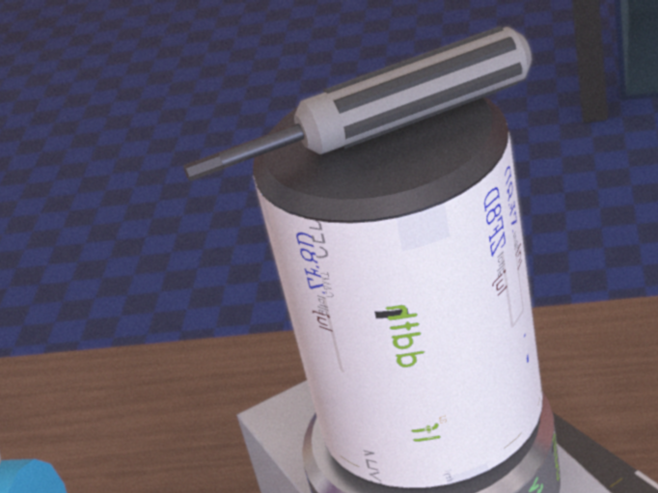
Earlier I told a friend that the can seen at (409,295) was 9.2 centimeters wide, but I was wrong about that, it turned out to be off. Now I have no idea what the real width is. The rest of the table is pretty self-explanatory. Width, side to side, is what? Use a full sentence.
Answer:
For the can seen at (409,295), the width is 7.1 centimeters.
